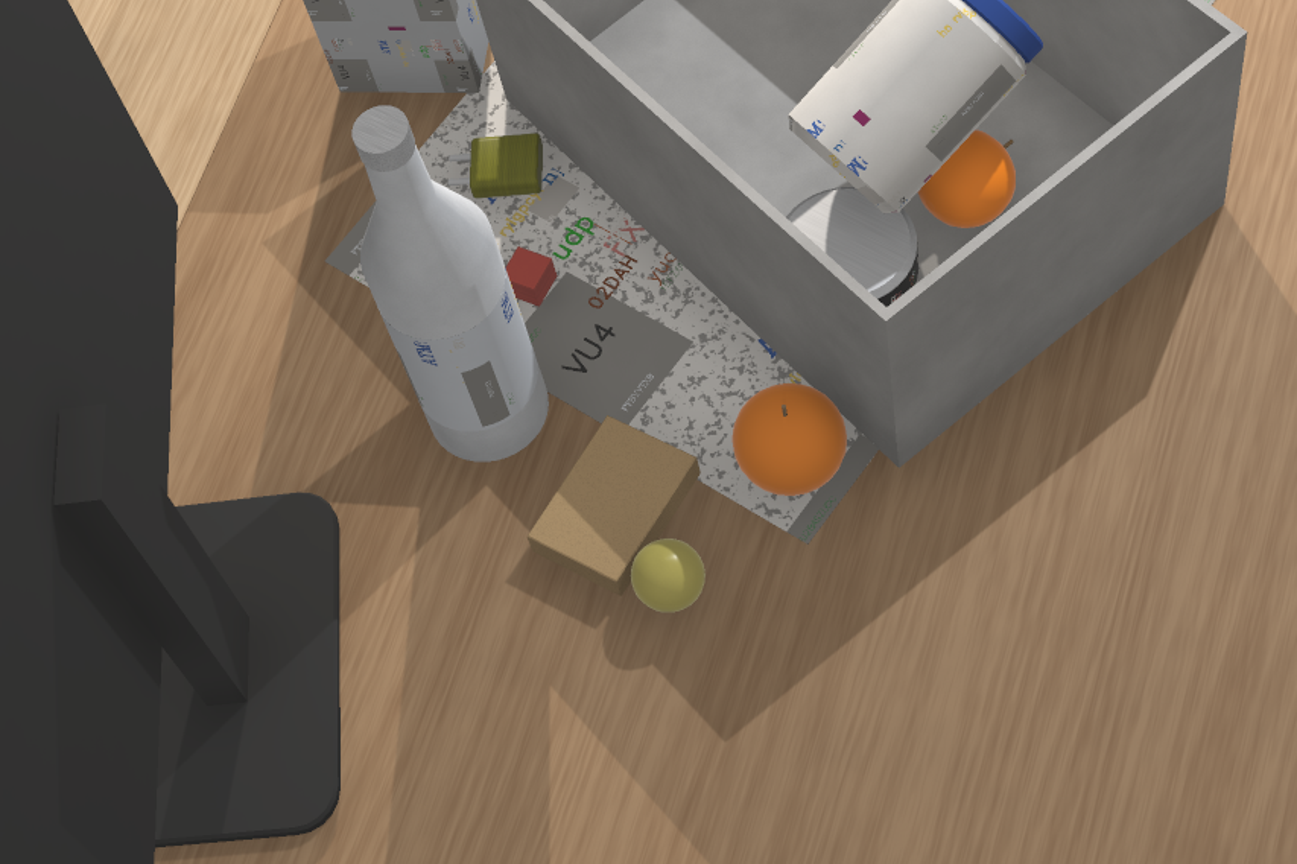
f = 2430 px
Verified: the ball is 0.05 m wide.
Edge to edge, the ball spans 0.05 m.
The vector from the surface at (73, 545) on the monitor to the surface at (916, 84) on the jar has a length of 0.66 m.
